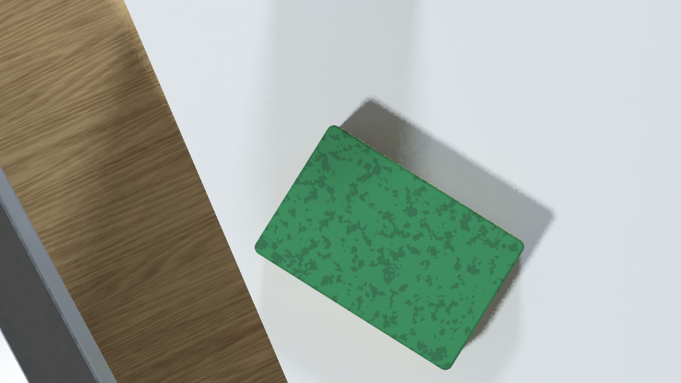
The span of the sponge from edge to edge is 65 millimetres.
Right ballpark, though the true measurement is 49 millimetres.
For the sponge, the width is 49 millimetres.
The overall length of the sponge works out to 75 millimetres.
